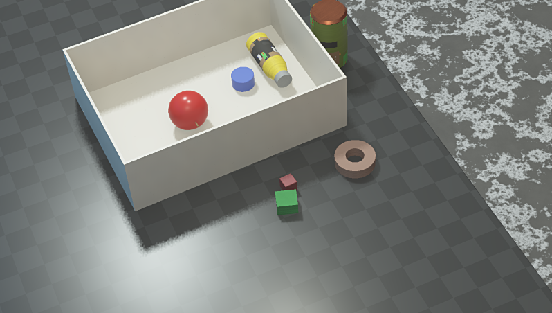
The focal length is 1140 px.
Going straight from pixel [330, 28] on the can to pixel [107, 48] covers 0.4 metres.
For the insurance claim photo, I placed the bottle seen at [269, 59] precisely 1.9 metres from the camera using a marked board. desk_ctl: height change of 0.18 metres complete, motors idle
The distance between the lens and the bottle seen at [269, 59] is 1.9 metres.
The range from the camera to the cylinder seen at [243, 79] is 1.9 metres.
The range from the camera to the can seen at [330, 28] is 1.85 metres.
